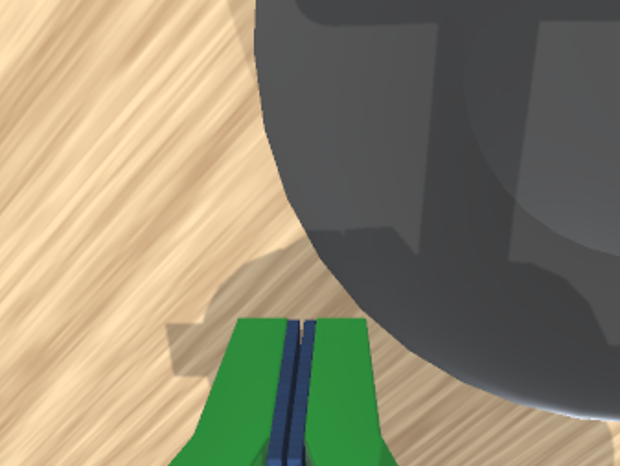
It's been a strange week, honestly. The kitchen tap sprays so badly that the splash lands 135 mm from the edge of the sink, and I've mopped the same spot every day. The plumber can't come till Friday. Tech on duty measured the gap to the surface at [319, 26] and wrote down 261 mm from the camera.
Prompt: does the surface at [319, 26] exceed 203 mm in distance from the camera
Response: Yes

